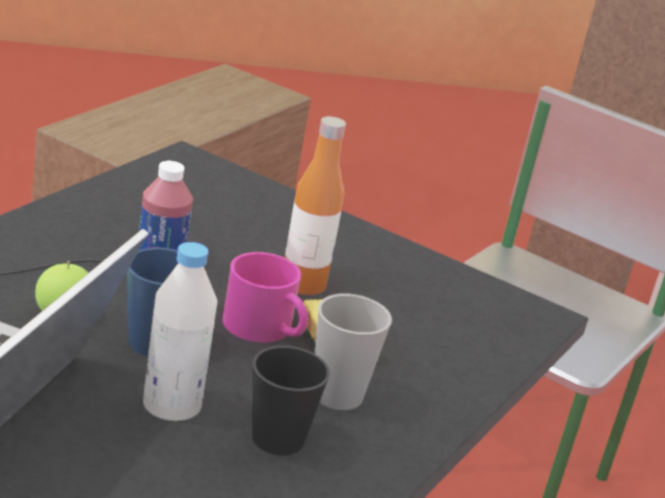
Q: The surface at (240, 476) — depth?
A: ~4.2 ft
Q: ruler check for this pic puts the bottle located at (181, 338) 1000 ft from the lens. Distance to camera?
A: Roughly 4.2 ft. The 1000 ft figure must have the wrong number or unit.
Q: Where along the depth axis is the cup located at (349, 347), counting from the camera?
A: ~4.5 ft
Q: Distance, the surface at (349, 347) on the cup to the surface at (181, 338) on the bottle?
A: ~0.6 ft
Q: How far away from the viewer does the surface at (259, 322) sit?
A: ~4.9 ft
